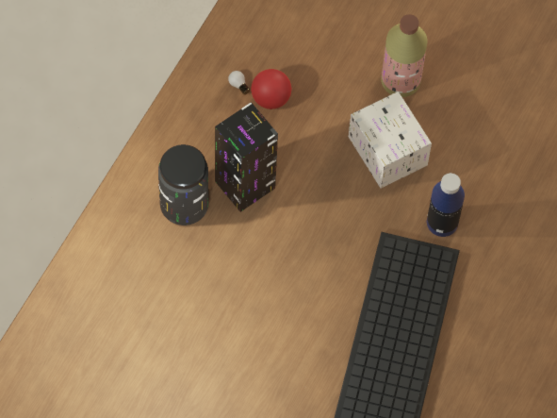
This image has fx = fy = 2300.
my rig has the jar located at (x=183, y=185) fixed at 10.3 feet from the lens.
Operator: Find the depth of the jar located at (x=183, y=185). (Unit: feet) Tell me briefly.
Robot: Using the given value, 10.3 feet.
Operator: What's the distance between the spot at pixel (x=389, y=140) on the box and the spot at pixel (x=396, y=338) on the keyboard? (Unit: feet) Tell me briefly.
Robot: 0.9 feet
